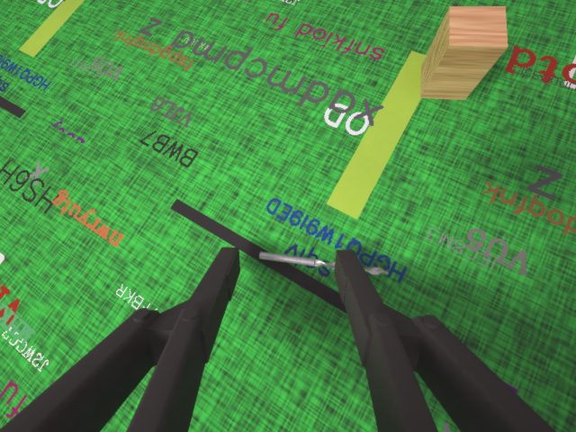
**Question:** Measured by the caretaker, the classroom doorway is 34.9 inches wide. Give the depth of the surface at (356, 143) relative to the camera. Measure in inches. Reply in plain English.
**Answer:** Maybe 5.9 inches.

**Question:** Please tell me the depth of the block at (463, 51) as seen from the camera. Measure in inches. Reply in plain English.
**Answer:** Roughly 4.7 inches from the viewpoint.

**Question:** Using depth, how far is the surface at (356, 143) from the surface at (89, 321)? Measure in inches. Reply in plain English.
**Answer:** Roughly 7.2 inches.

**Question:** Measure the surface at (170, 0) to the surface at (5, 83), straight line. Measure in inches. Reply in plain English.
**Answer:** Straight line: 5.7 inches.

